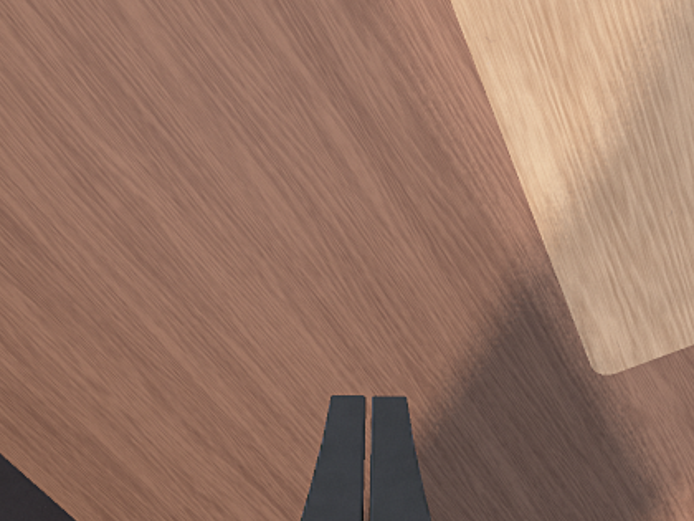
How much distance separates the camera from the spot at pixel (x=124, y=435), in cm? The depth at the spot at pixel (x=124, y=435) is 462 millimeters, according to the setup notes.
46.2 cm from the camera.
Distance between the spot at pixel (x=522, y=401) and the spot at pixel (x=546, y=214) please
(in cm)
13.6 cm
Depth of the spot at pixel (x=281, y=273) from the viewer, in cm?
That's 40.4 cm.
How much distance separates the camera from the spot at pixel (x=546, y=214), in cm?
38.3 cm from the camera.
